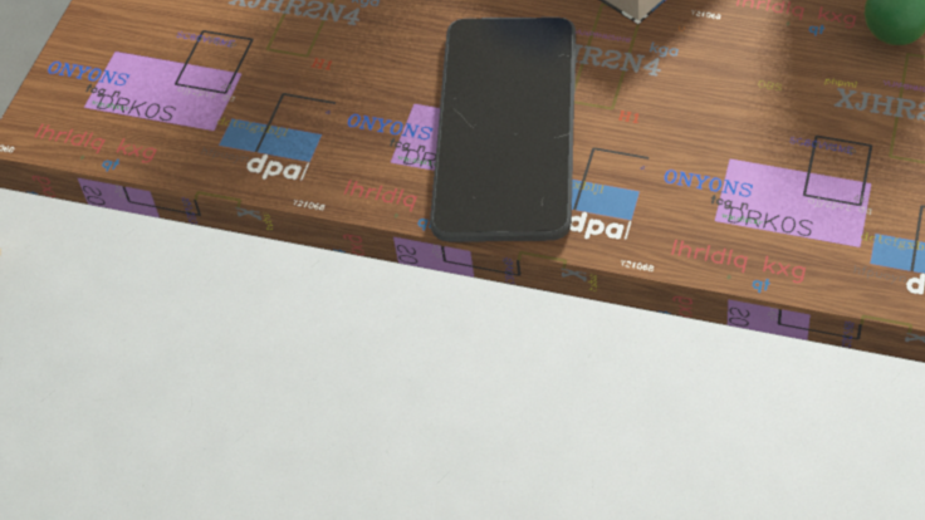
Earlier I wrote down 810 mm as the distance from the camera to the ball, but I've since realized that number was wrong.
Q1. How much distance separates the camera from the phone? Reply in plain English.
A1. That's 1011 mm.

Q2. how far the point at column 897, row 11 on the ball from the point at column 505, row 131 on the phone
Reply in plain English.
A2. I get 237 mm.

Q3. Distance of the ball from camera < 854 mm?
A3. No

